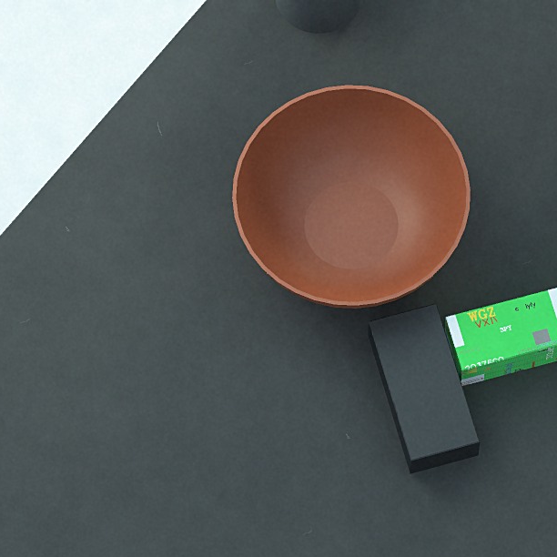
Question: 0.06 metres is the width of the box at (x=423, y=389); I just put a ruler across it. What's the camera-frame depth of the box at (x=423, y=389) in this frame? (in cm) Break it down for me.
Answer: Actual span ≈ 6.0 cm (given)
Opposite edges: (388, 399), (458, 377)
Span in pixels = √((458 - 388)² + (399 - 377)²) = 73 px
Focal length ≈ 3160 px
Depth = focal length × actual span / span in pixels = 3160 × 6.0 / 73 = 259.7 cm
